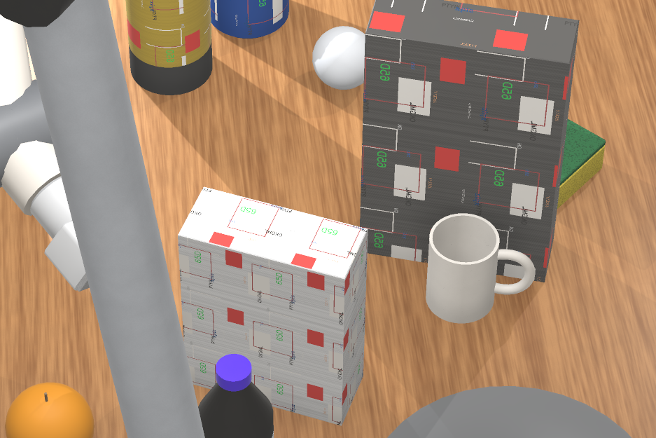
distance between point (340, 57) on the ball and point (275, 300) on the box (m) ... 0.44
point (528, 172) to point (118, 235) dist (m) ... 0.67
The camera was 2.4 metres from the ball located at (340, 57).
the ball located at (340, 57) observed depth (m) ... 2.4
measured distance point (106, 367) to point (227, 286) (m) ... 0.2
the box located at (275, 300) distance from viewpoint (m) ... 2.04
